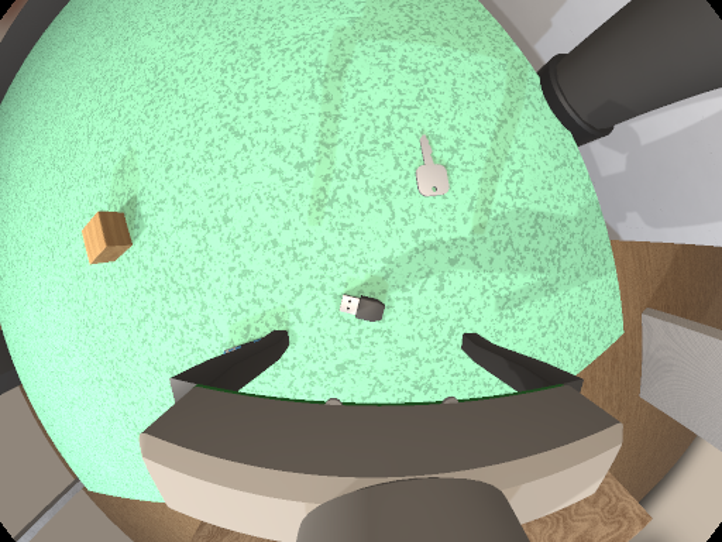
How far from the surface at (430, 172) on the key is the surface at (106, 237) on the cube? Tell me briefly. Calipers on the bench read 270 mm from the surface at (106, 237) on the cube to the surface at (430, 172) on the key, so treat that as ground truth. Straight line: 270 mm.
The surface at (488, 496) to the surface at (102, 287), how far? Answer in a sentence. It comes to 341 mm.
